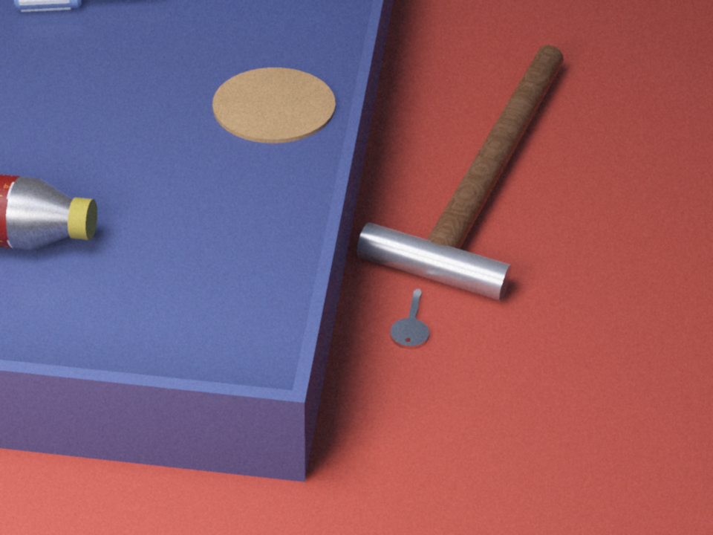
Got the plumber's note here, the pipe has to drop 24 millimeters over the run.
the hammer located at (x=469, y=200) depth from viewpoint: 960 millimeters
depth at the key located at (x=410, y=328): 889 millimeters
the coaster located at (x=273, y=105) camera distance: 1073 millimeters
